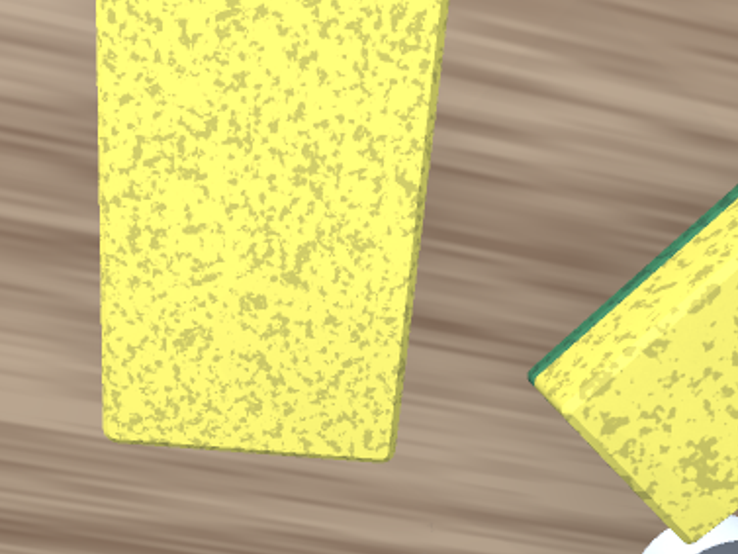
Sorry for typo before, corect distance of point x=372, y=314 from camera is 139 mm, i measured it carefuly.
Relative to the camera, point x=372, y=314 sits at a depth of 139 mm.
